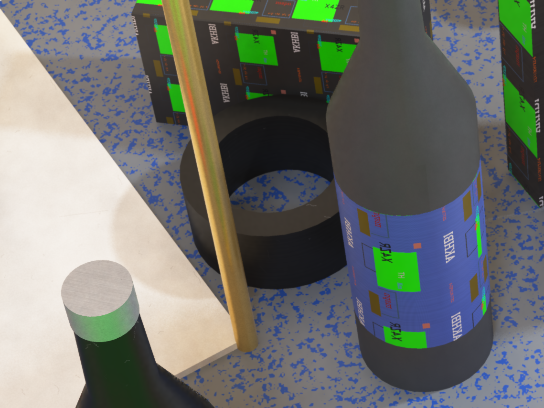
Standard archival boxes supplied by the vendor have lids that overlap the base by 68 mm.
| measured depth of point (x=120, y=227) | 1335 mm |
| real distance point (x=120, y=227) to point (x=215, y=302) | 86 mm |
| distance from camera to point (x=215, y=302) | 1288 mm |
